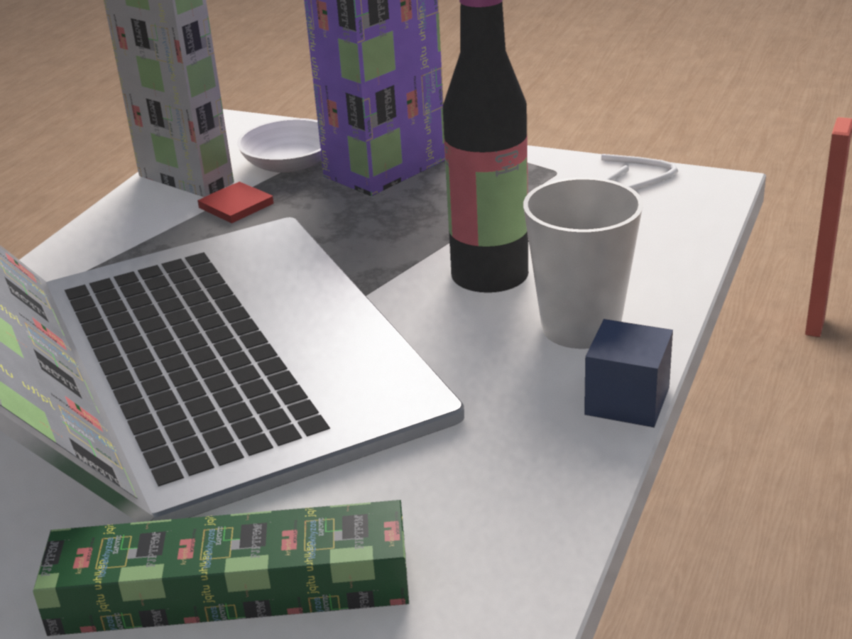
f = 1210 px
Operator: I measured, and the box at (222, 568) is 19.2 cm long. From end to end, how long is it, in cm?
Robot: 19.2 cm
